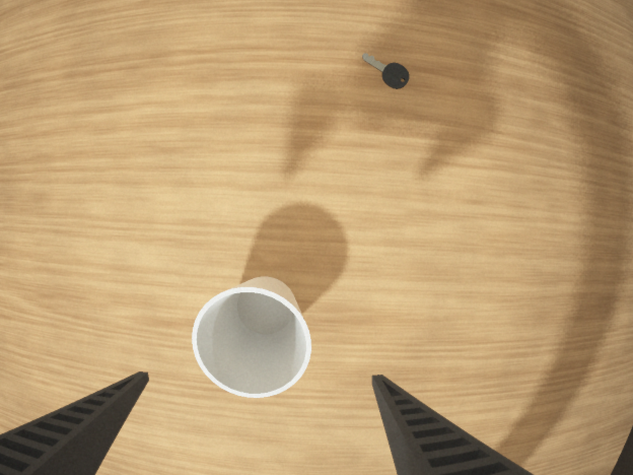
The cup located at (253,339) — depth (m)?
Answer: About 0.285 meters from the camera.
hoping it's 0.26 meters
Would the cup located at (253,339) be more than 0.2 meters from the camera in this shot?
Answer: yes
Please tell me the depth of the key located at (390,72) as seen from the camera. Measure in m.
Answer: Looks like 0.28 meters.
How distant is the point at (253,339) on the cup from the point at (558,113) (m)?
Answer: Around 0.357 meters.
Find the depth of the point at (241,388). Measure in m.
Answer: Estimated at 0.221 meters.
